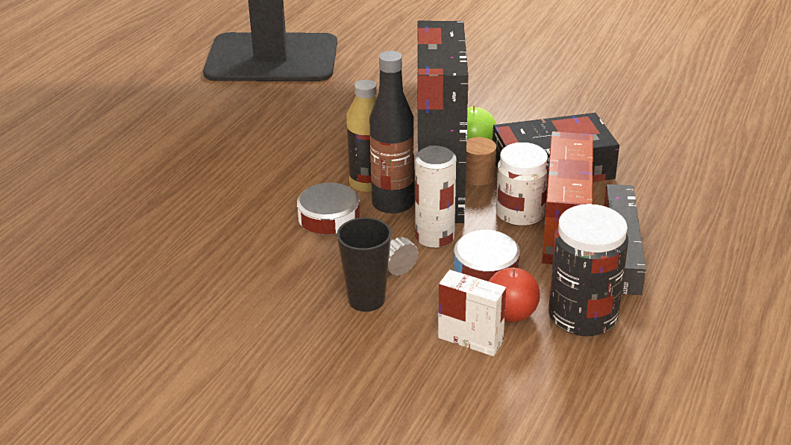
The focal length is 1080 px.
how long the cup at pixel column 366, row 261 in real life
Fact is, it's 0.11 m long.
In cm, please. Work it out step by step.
Physical size = 11.0 cm (as stated)
So the length is 11.0 cm.
